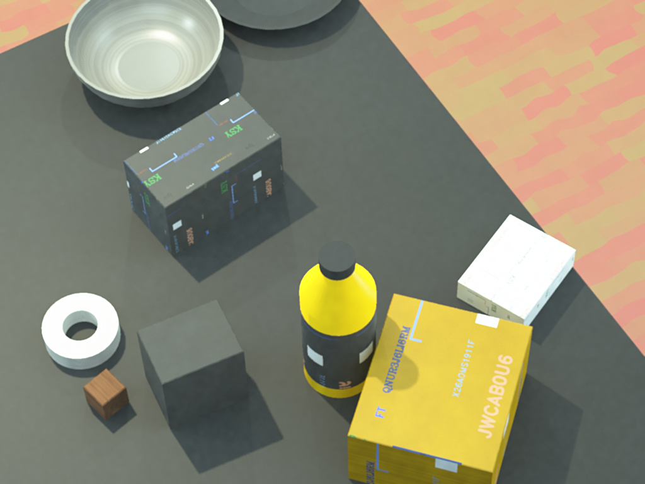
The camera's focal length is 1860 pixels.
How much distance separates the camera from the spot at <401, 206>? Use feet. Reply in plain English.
Approximately 5.7 ft.
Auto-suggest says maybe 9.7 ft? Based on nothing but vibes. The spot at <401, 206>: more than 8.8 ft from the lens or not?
no
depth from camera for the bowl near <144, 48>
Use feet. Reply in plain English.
That's 6 ft.
